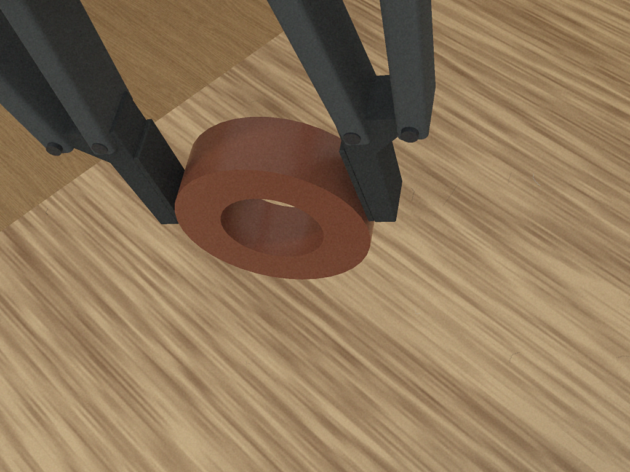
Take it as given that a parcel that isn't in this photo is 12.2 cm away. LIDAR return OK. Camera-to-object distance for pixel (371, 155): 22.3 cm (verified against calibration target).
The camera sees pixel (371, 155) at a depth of 22.3 cm.
